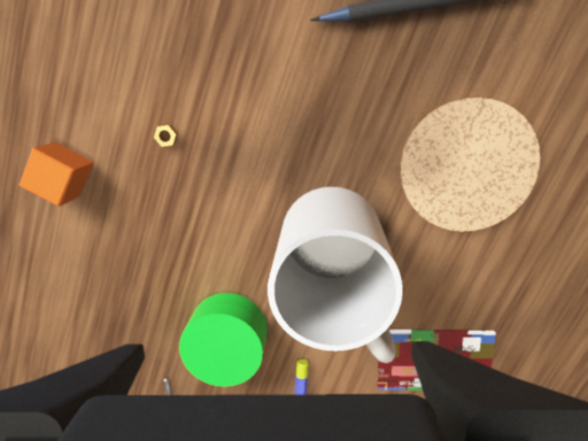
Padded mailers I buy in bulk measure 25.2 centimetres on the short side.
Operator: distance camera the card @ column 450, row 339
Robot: 34.6 centimetres.
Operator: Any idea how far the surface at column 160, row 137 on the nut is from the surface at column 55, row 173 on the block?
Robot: 7 centimetres.
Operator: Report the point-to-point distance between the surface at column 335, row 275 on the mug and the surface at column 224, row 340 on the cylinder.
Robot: 9.2 centimetres.
